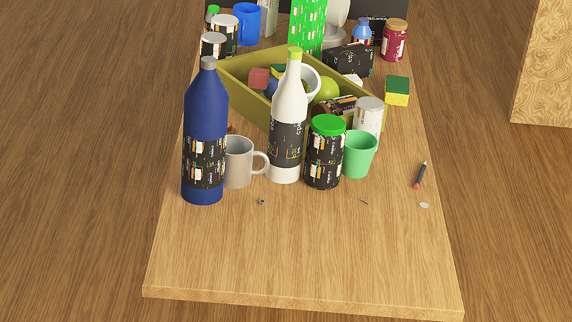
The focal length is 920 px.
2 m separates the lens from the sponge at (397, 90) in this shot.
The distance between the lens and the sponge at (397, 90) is 2 m.
